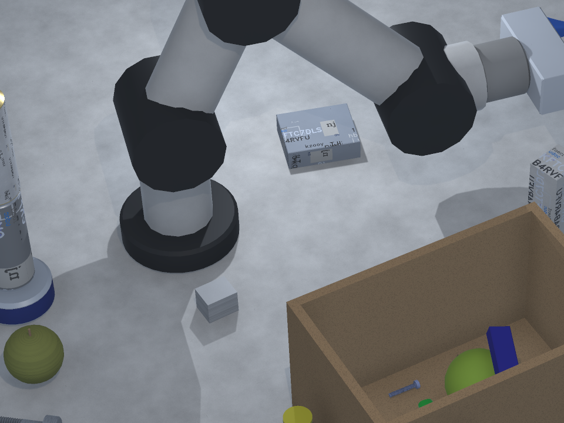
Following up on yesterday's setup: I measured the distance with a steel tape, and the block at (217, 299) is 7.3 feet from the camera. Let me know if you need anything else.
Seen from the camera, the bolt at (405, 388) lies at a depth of 7.1 feet.
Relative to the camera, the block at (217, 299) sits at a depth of 7.3 feet.
